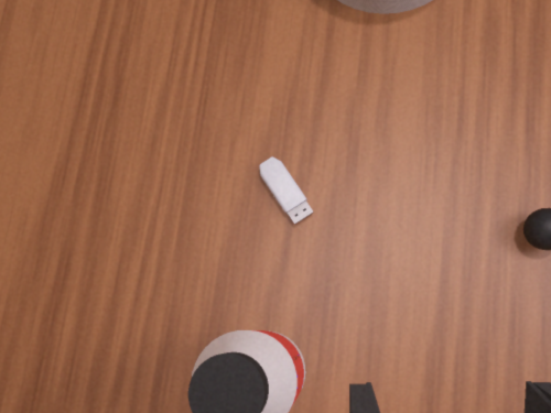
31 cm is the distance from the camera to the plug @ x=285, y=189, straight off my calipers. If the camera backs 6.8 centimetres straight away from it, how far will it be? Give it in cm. 37.8
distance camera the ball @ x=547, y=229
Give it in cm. 26.9
